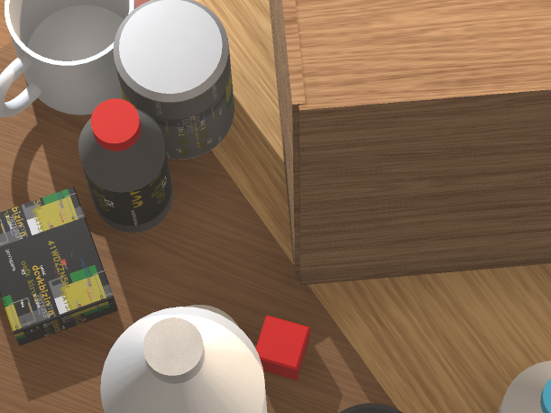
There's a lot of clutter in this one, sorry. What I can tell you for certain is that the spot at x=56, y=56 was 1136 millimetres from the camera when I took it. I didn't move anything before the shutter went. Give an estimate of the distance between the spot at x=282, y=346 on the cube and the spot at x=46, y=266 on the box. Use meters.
0.14 meters
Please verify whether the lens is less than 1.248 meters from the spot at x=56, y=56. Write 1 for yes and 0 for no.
1
